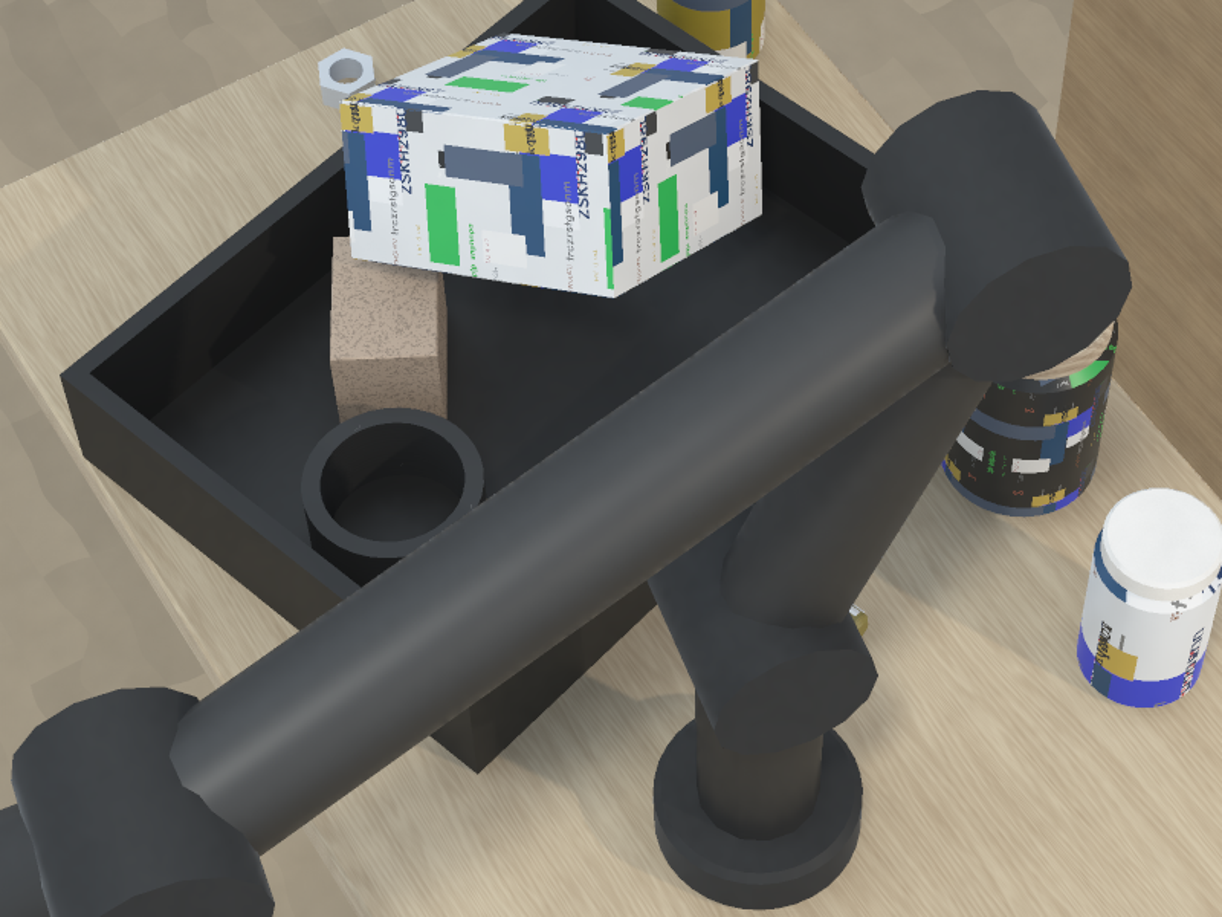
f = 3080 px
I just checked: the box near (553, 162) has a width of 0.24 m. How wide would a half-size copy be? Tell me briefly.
That would be 0.12 m.
